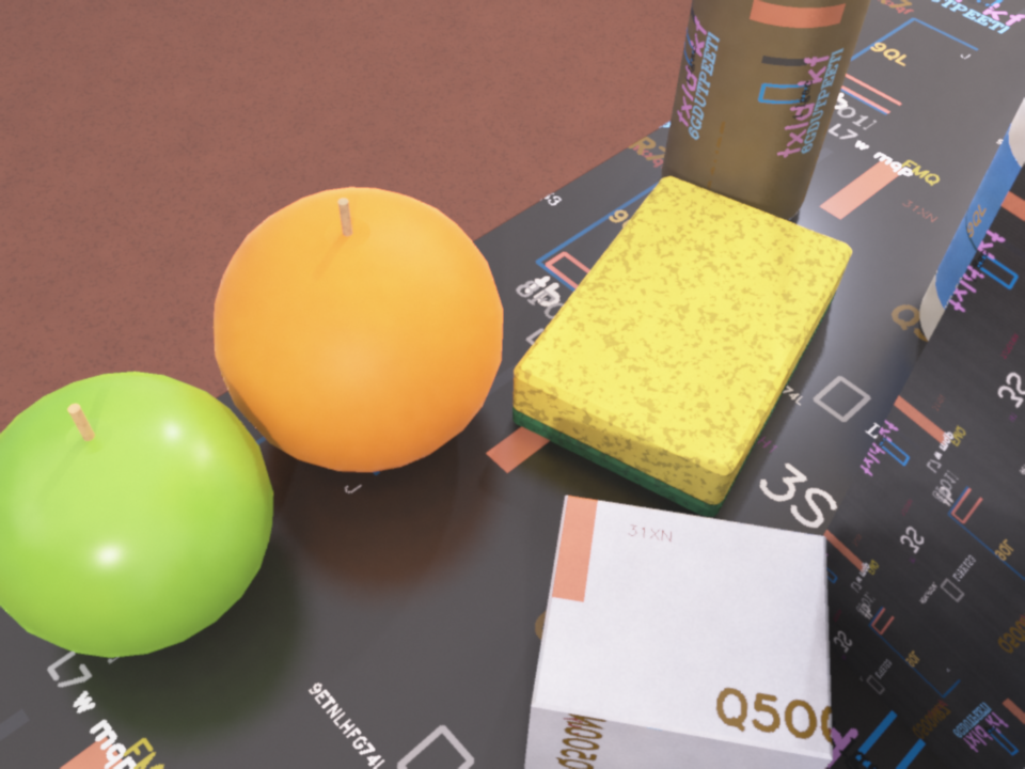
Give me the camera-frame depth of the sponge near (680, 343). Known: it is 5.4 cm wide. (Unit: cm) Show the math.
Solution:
True size = 5.4 cm (given)
Edges: (583, 281), (783, 389)
Apparent size = sqrt((783 - 583)^2 + (389 - 281)^2) = 227 px
Focal length: about 990 px
Distance = focal length * true size / apparent size = 990 * 5.4 / 227 = 23.6 cm
